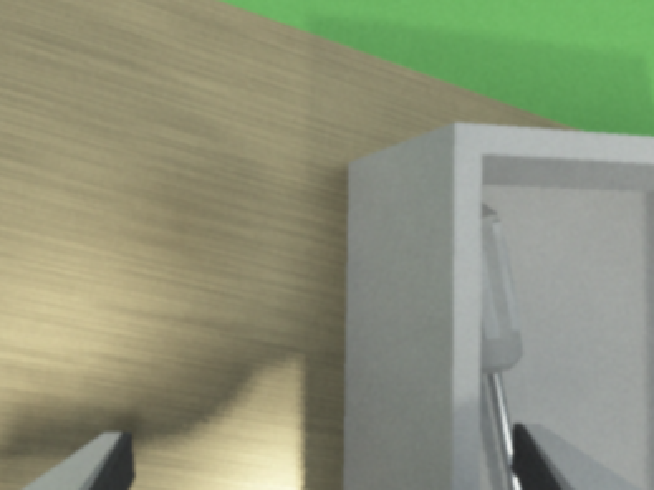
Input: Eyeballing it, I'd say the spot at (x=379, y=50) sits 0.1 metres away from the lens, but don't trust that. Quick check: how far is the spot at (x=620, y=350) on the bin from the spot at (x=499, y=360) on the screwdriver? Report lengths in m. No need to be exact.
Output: 0.05 metres
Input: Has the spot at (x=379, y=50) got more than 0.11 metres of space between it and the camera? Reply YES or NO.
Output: YES
